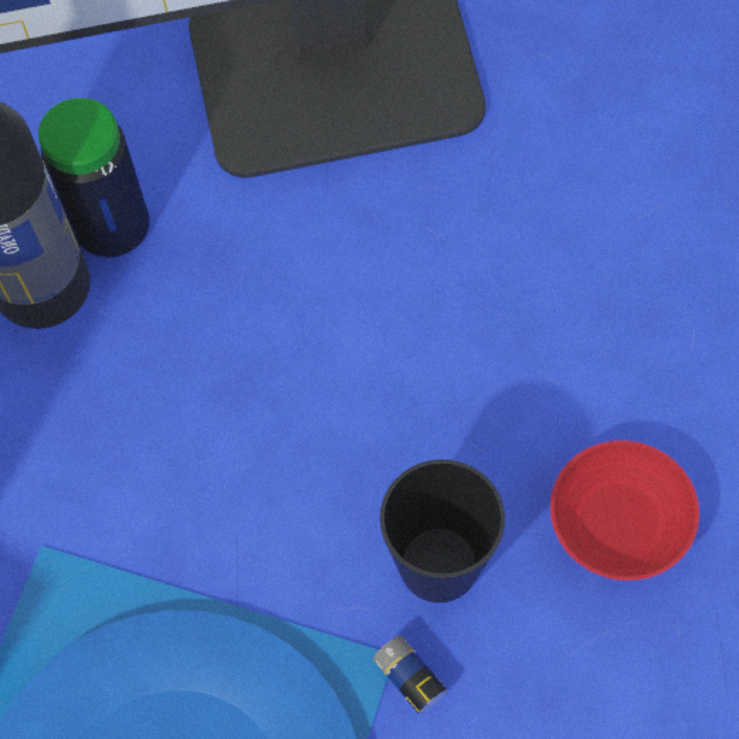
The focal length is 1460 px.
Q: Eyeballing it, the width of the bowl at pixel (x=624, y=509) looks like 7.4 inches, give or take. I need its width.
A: About 4.1 inches across.
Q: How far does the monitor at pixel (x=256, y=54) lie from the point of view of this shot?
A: Estimated at 46.6 inches.
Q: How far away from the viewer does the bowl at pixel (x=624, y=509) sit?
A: That's 41.7 inches.
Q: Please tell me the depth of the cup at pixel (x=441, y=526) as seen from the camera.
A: It's 41.5 inches away.
